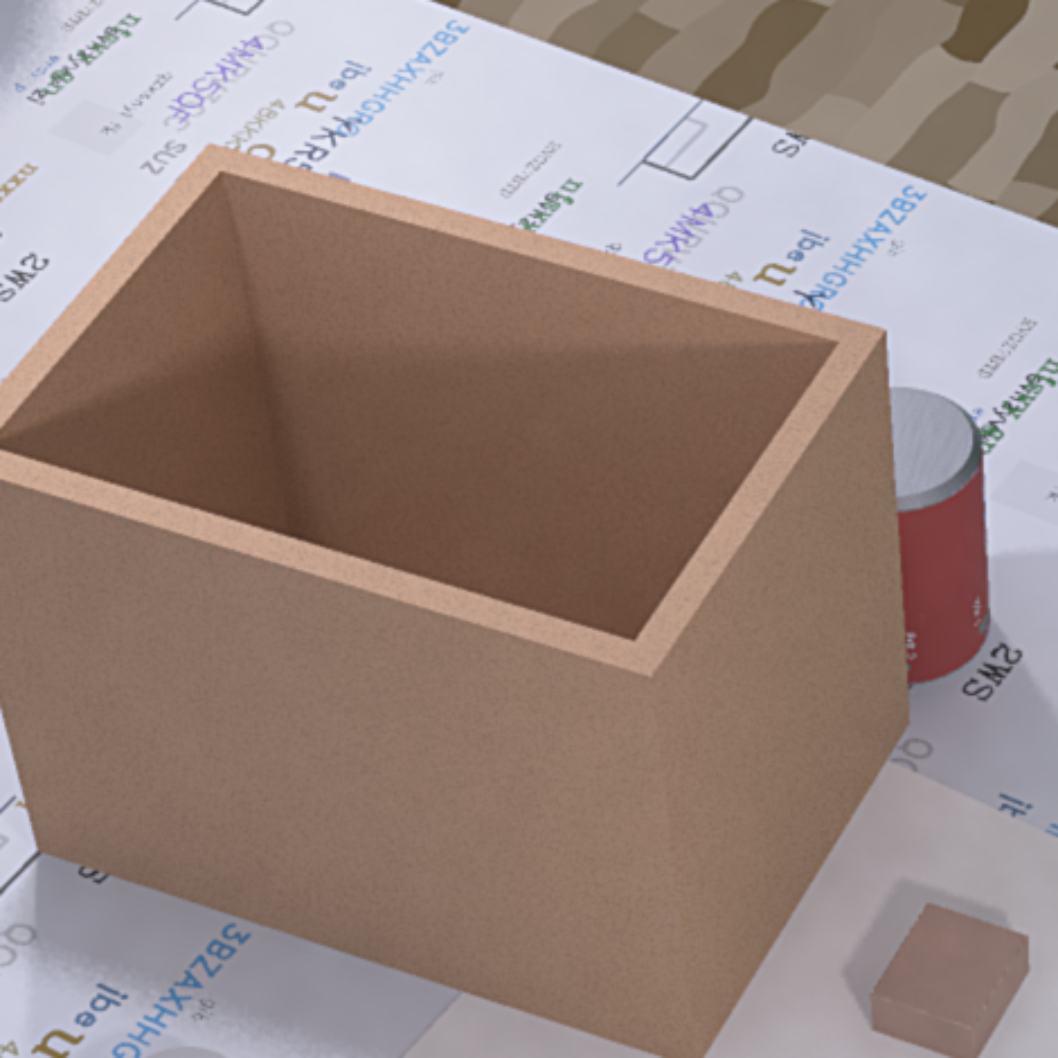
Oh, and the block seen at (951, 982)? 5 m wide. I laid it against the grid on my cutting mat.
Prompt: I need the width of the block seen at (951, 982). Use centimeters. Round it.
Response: Roughly 5 cm. The 5 m figure must have the wrong number or unit.

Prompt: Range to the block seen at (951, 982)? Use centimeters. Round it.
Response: 181 cm.

